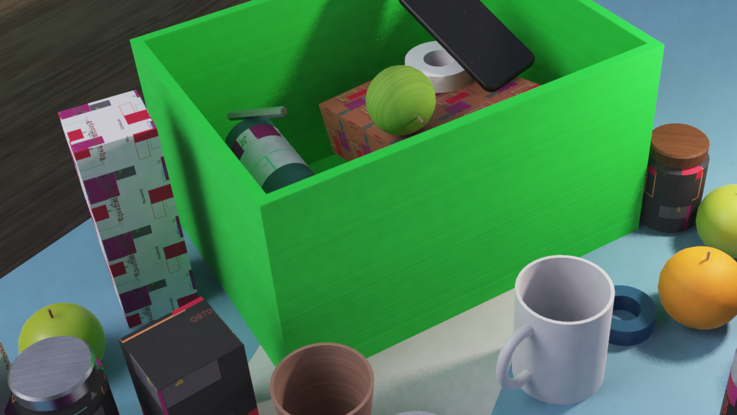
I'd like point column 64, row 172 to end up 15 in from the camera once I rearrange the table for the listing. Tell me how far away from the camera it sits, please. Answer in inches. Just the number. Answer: 51.4
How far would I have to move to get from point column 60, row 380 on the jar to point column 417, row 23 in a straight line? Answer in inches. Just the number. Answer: 22.8
